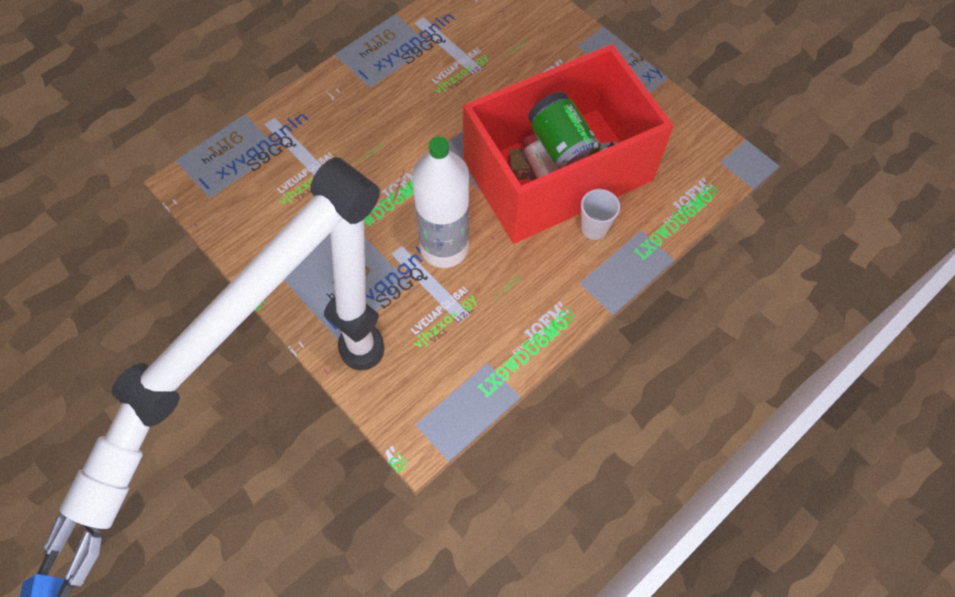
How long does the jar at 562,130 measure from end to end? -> around 12 cm
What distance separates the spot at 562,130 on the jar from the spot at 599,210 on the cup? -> around 18 cm
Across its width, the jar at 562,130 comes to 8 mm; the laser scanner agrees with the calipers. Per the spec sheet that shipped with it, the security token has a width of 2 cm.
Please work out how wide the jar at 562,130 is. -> I think there's been a mix-up: it looks like 8 cm, not 8 mm.
